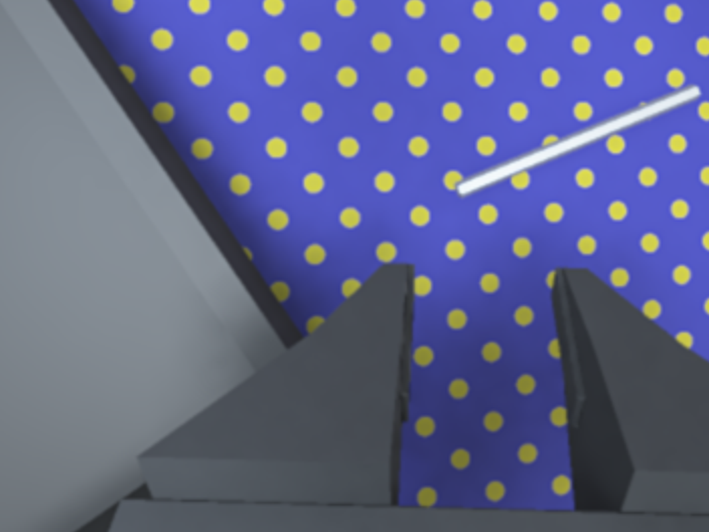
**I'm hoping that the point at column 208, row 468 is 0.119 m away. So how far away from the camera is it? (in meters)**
Somewhere near 0.09 m.

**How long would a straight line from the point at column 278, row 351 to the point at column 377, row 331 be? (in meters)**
That's roughly 0.036 m.

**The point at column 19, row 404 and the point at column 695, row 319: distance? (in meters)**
I'd say 0.164 m.

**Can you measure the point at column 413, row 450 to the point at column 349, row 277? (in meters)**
0.045 m

